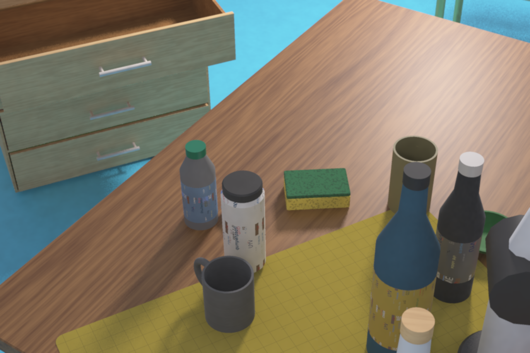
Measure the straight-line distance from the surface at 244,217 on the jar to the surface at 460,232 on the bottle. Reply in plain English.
Around 286 millimetres.

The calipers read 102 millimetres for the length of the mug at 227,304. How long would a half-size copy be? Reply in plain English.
It works out to 51 millimetres.

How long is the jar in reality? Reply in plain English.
It's 128 millimetres long.

